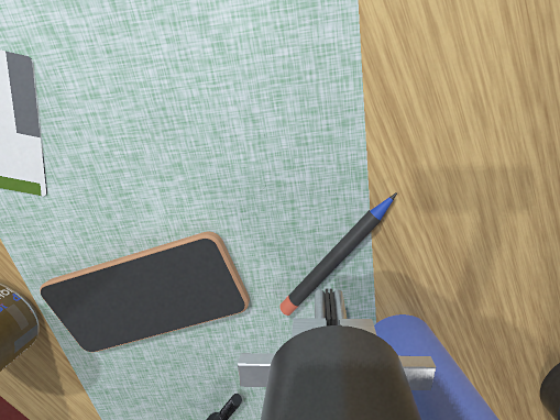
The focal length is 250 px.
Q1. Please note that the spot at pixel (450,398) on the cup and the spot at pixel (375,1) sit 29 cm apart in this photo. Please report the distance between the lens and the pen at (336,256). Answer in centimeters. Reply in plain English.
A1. That's 22.8 cm.

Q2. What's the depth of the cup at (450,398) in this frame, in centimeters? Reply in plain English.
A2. Depth: 17.5 cm.

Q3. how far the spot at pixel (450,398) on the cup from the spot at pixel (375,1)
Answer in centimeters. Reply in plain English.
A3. Straight line: 29 cm.

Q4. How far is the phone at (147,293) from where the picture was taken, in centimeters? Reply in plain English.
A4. That's 26.6 cm.

